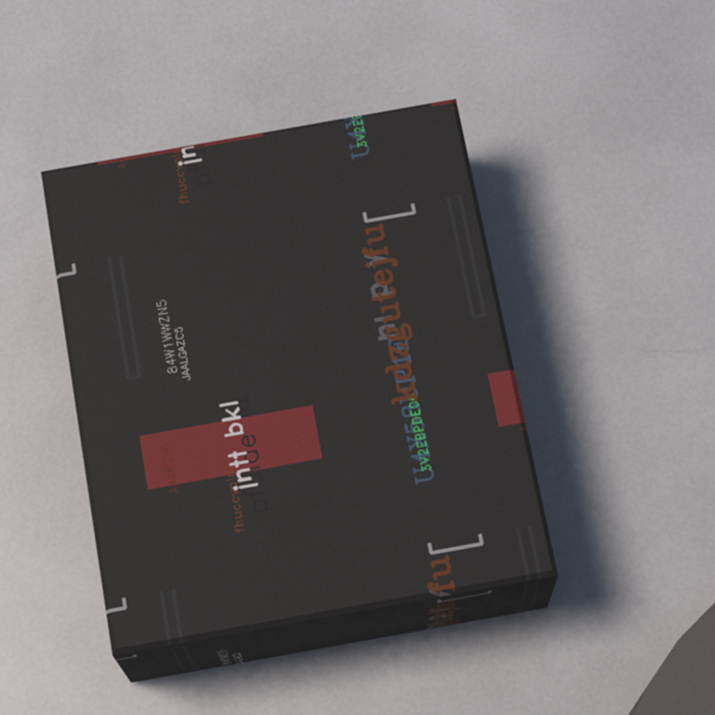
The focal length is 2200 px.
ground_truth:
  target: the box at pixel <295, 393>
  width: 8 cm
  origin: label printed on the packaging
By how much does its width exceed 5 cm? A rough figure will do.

3 cm

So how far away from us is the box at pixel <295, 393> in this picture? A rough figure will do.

40 cm

